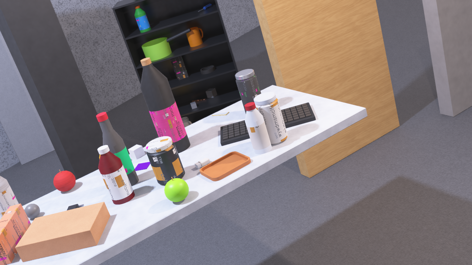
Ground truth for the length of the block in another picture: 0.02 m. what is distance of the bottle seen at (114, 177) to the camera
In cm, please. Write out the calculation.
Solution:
True span ≈ 17.3 cm
Opposite edges: (101, 146), (125, 202)
Apparent span = √((125 − 101)² + (202 − 146)²) = 61 px
Focal length ≈ 560 px
Depth = focal length × true span / apparent span = 560 × 17.3 / 61 = 158.8 cm
